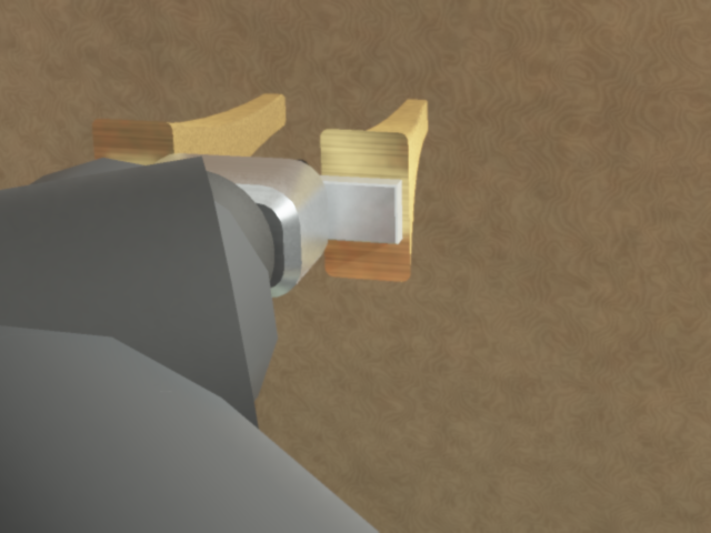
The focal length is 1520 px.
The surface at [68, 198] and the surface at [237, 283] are 0.06 m apart.
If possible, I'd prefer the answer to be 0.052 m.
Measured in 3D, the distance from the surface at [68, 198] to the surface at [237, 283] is 0.06 m.
